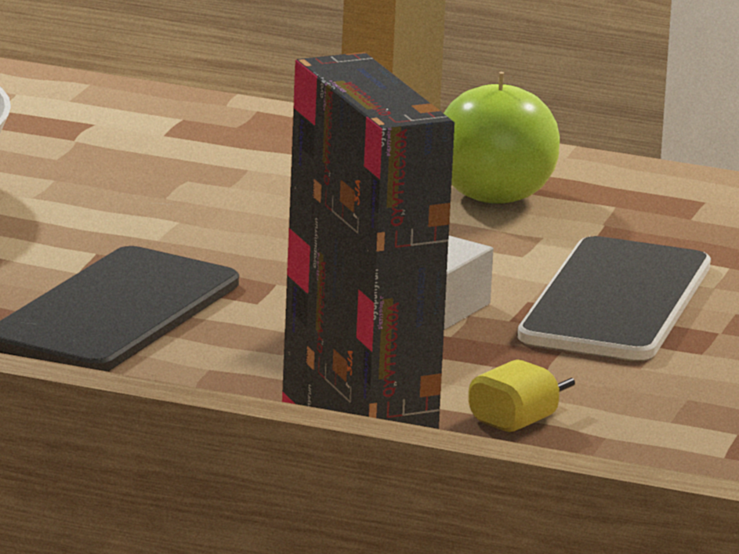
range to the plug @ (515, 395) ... 7.9 feet
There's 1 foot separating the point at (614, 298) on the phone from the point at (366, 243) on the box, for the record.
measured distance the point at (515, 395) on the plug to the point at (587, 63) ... 10.3 feet
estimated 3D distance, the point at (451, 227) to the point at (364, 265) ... 1.3 feet
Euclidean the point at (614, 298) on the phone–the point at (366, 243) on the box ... 1 foot
